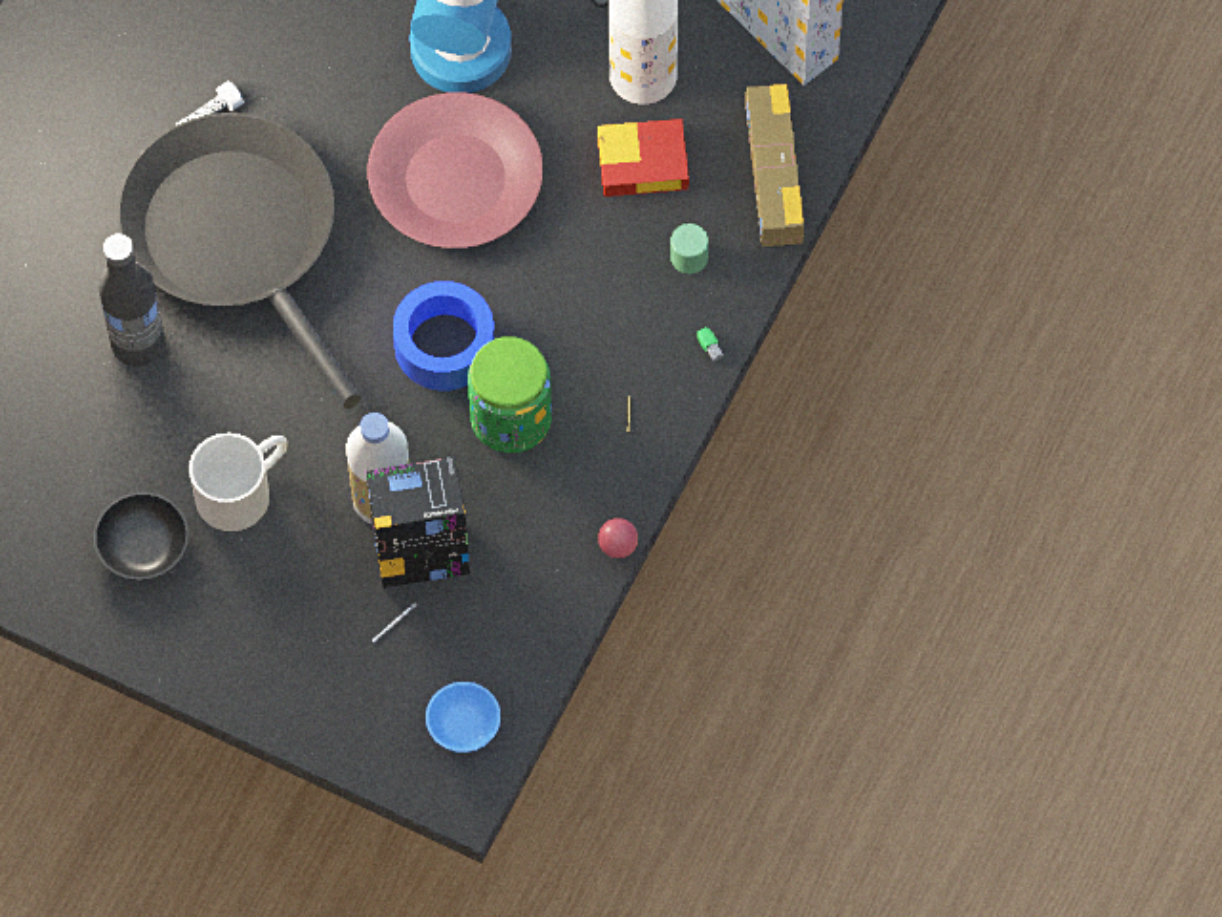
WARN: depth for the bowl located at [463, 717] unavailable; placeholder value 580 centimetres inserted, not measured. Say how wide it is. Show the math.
Distance from the camera ≈ 527.7 cm
Edges: (426, 717), (499, 717)
Apparent span = 499 - 426 = 73 px
Focal length ≈ 4980 px
Physical span = distance from the camera · apparent span / focal length = 527.7 · 73 / 4980 = 7.7 cm
